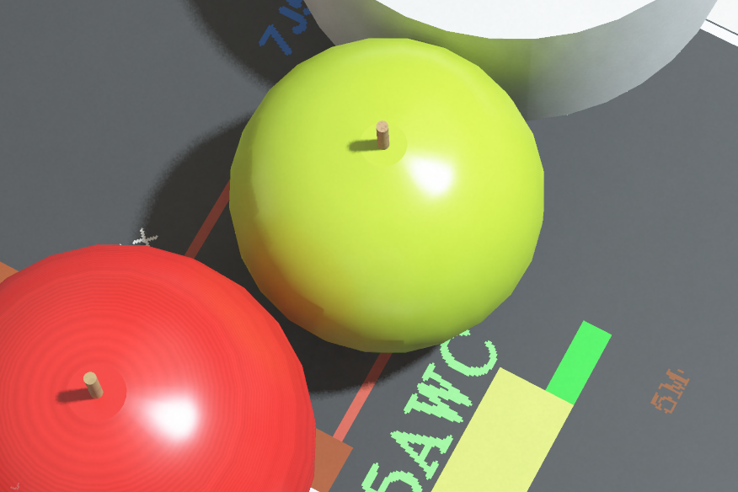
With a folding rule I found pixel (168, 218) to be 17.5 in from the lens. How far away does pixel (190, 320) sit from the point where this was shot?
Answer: 15.2 in.
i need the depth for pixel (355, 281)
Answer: 15.8 in.
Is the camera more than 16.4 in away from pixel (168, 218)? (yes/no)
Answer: Yes.
